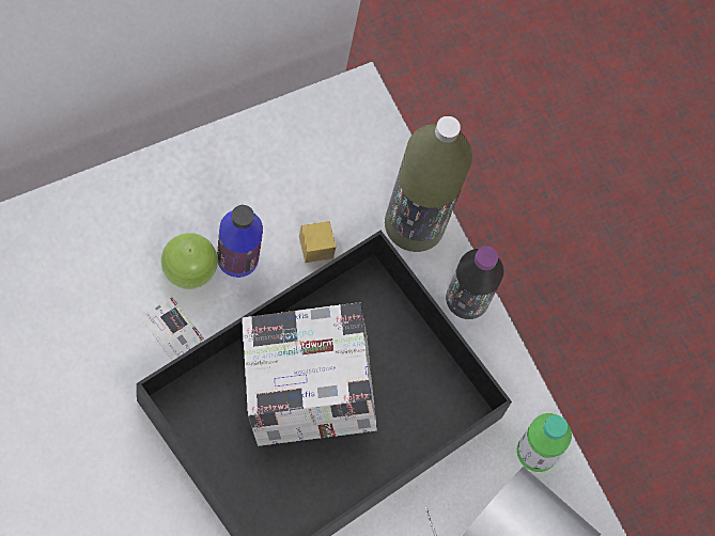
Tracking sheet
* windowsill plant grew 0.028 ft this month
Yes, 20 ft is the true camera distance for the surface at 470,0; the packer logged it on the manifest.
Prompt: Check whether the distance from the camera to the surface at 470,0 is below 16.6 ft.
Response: No

